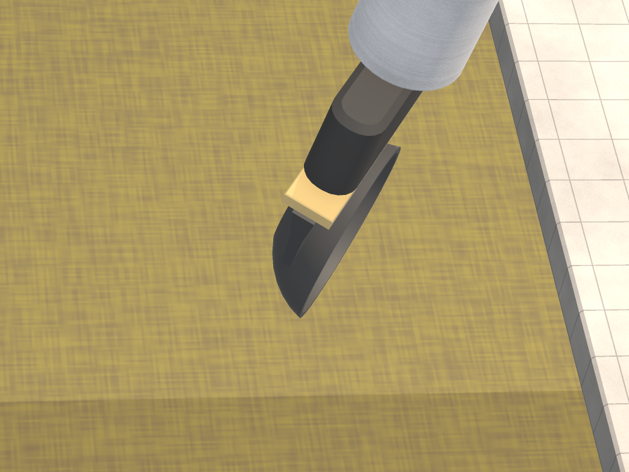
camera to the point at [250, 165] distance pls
Approximately 2.674 m.
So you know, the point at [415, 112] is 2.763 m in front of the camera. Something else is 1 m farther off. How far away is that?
3.763 m.
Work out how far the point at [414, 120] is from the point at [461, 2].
Approximately 1.772 m.
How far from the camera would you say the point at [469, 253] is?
Approximately 2.632 m.
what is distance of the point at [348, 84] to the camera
Approximately 1.02 m.
